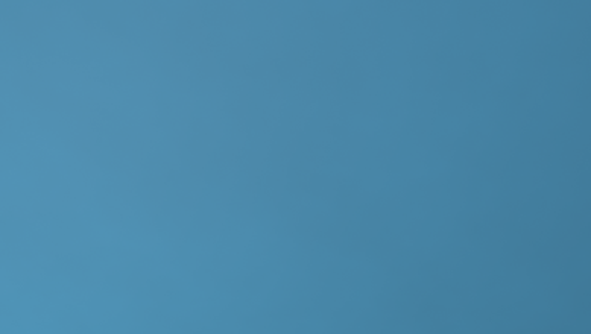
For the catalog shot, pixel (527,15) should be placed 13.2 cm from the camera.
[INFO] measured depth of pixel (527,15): 25.4 cm
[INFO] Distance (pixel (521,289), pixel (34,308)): 27 cm
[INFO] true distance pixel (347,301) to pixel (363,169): 9 cm
